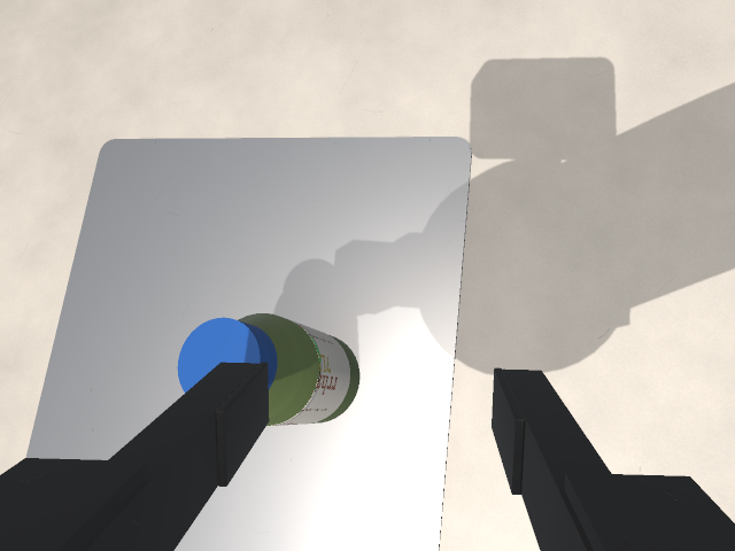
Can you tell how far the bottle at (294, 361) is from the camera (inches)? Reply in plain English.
The z-distance from the camera to the bottle at (294, 361) is 8 in.
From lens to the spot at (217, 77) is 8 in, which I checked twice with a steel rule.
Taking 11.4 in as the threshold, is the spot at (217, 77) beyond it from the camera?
No.
